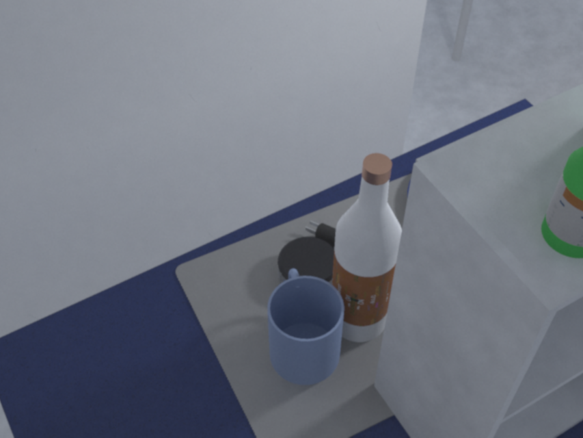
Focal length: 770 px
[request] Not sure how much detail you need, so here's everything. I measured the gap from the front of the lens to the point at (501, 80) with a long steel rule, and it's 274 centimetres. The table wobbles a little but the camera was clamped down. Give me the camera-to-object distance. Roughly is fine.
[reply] 274 centimetres
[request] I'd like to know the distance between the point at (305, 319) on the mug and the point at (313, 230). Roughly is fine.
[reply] 16 centimetres
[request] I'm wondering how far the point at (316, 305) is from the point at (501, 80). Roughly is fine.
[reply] 186 centimetres
